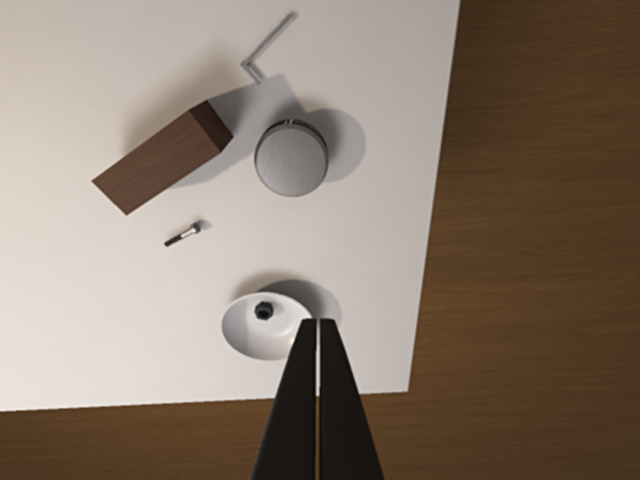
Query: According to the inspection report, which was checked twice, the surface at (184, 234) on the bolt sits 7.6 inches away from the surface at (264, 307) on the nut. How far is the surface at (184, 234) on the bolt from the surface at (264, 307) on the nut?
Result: 7.6 inches
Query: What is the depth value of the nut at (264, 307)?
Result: 24.4 inches
